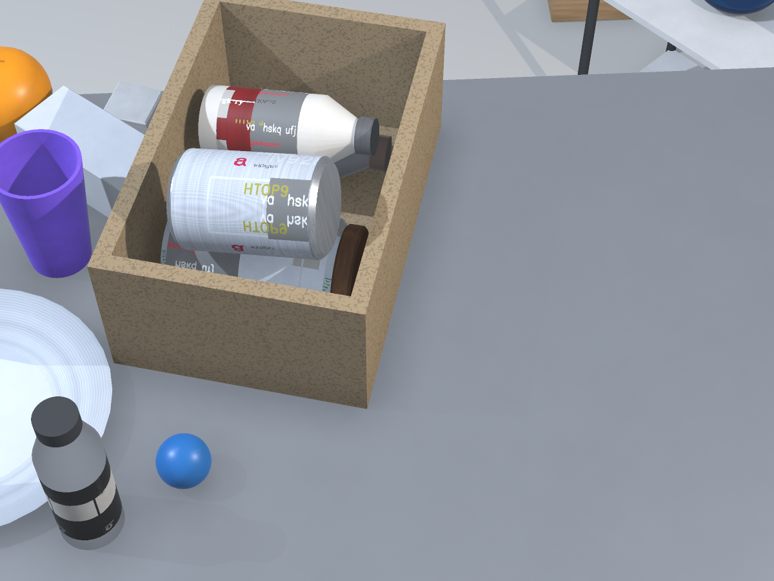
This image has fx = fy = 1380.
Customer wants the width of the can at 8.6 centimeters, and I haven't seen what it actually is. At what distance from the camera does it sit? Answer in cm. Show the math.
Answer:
True span ~ 7.3 cm
Endpoints: (250, 254), (257, 151)
Span in the image = sqrt((257 - 250)**2 + (254 - 151)**2) = 103 px
Depth = focal length * true span / span in the image = 1380 * 7.3 / 103 = 97.8 cm
